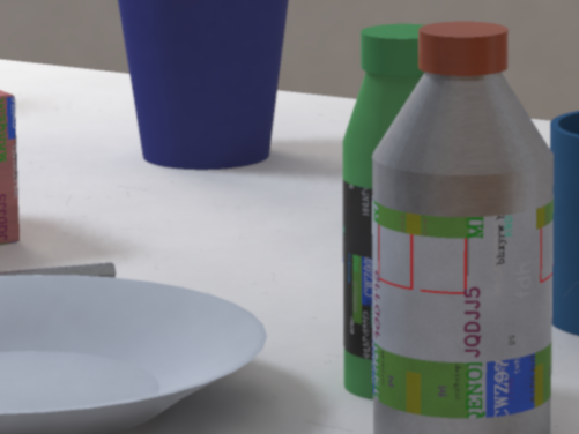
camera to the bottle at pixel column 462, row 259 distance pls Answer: 1.01m
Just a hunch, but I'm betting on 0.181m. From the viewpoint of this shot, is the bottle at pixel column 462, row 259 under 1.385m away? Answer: yep
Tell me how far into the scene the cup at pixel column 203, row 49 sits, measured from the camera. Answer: 1.434m
